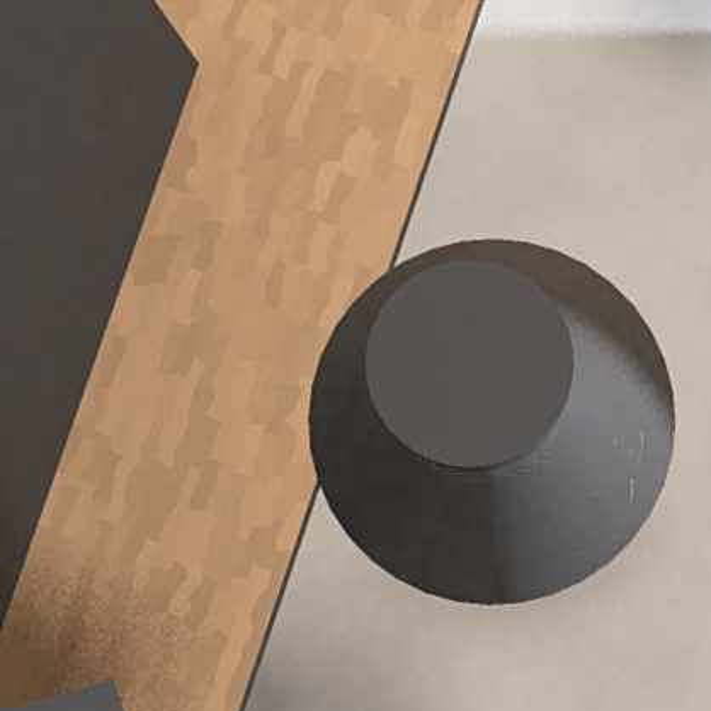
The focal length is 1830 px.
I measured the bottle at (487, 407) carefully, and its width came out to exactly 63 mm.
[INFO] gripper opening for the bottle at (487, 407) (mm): 63
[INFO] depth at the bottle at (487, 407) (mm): 222
